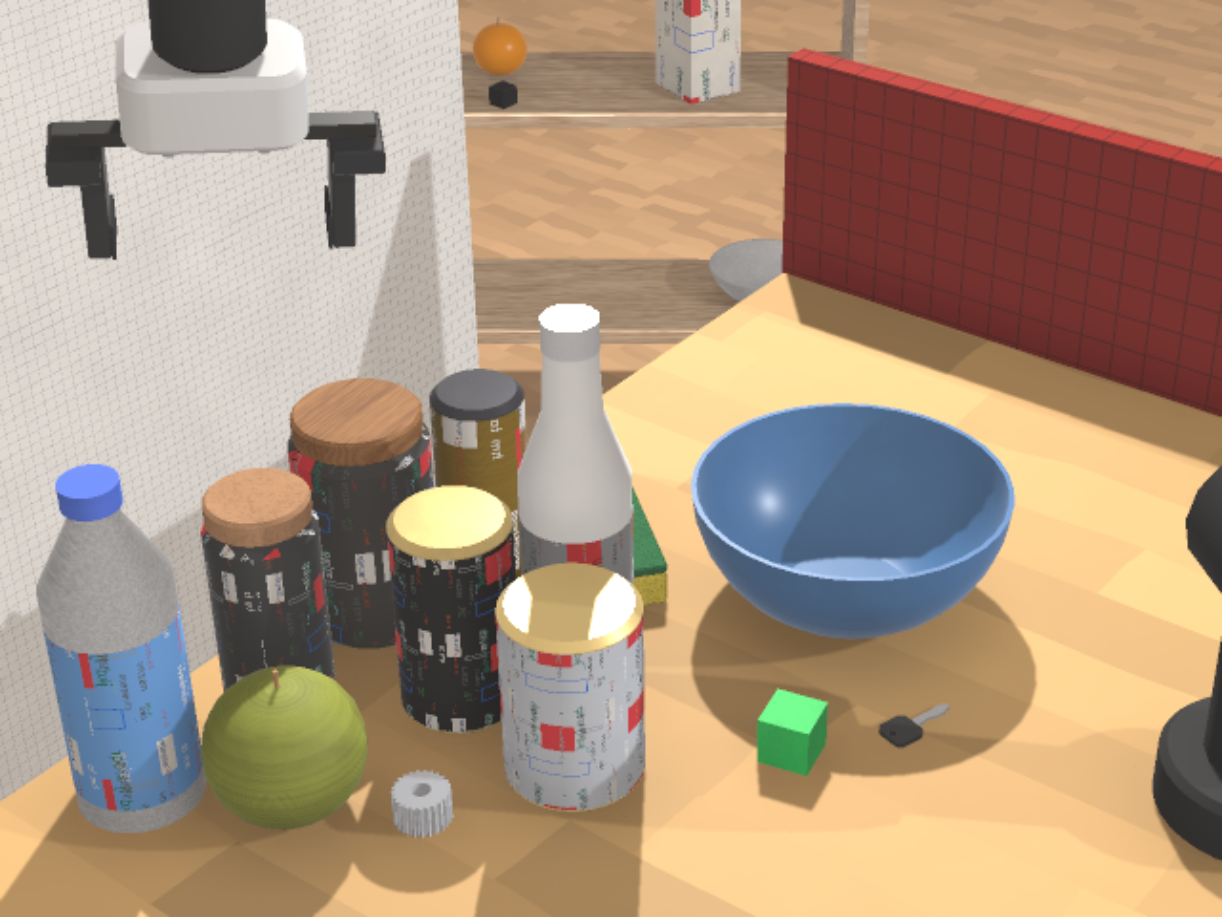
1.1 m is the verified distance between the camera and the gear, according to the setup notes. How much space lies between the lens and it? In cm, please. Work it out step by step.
Depth ~ 110.0 cm (given)
There's nothing to calculate: the depth is 110.0 cm.
